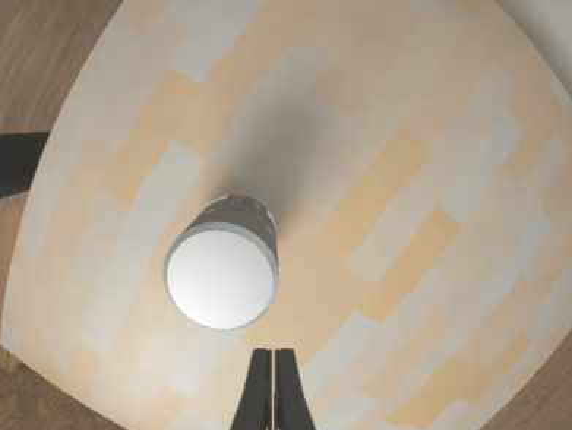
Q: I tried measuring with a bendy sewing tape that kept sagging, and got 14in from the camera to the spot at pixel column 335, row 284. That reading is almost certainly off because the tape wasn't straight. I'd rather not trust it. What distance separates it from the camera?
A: 12.2in.
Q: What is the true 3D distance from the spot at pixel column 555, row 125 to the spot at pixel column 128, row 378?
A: 24.2in.
